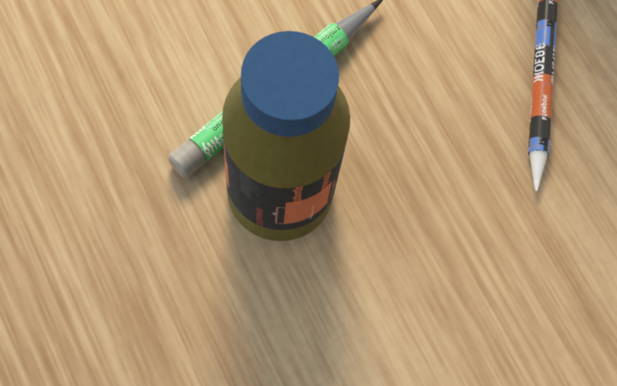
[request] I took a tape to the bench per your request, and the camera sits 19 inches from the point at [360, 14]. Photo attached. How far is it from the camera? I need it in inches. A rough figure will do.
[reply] 19 inches
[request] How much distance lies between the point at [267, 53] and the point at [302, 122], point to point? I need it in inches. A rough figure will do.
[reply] 1 inch
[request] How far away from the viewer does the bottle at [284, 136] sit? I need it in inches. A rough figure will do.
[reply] 14 inches
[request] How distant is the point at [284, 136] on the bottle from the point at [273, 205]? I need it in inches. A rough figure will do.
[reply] 2 inches
